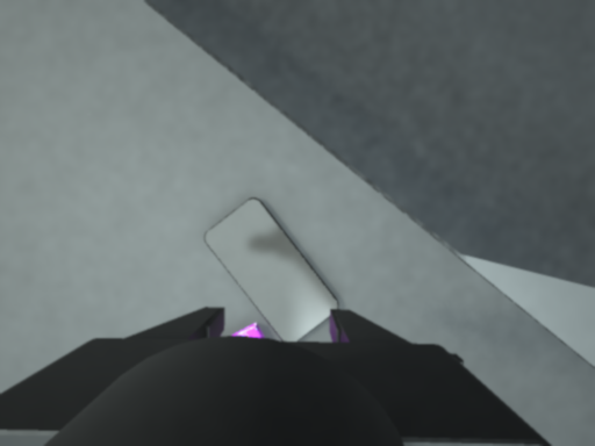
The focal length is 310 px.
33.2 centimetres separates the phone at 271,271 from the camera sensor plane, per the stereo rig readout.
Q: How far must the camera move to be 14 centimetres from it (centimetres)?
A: 19.2
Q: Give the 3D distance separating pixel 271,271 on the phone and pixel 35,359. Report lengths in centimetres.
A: 27.8
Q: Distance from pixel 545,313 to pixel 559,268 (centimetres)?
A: 70.4
